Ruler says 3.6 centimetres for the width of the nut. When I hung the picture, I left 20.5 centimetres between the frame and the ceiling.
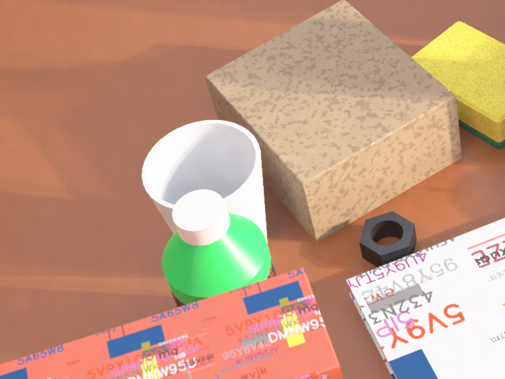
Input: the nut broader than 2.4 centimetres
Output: Yes.
